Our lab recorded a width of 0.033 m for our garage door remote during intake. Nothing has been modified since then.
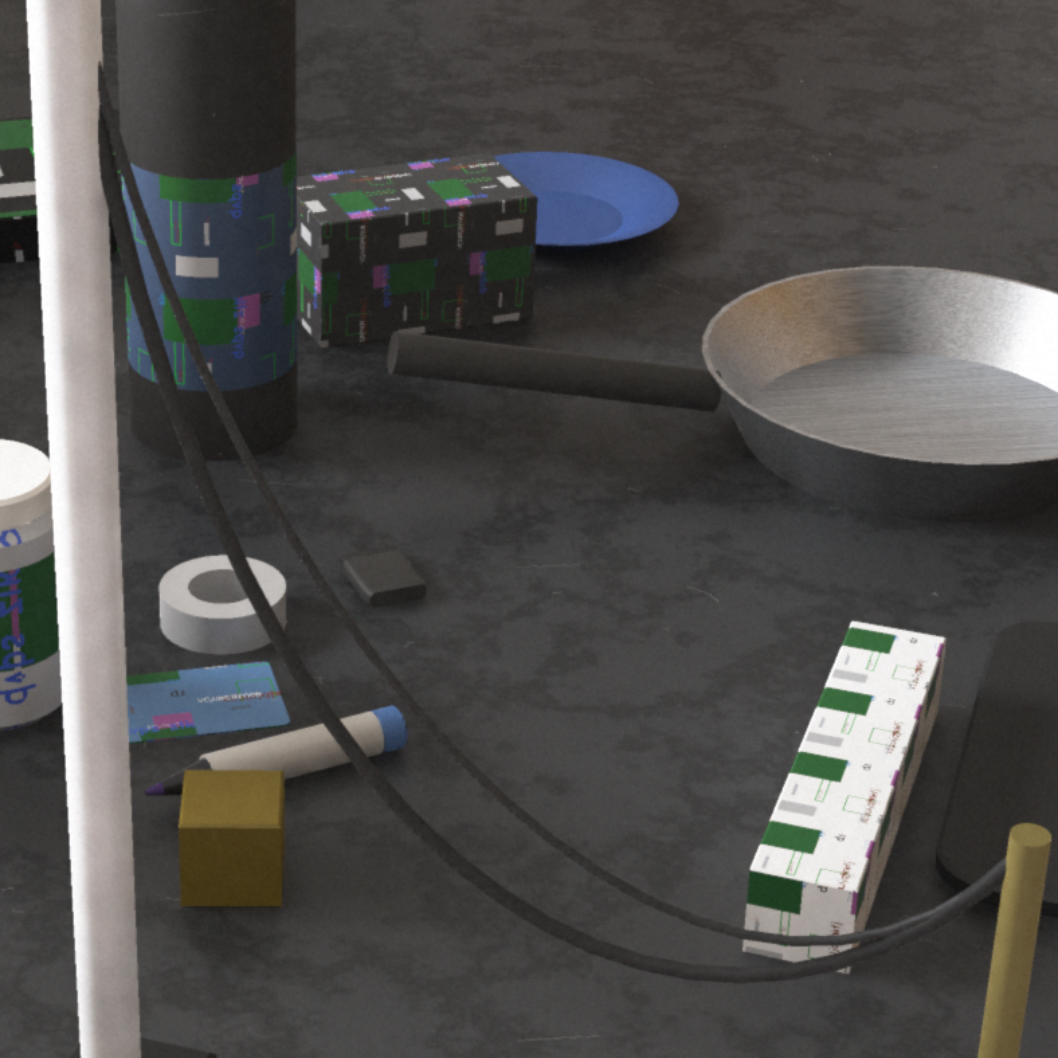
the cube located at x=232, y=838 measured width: 0.041 m
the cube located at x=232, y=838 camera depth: 1.106 m
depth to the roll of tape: 1.292 m
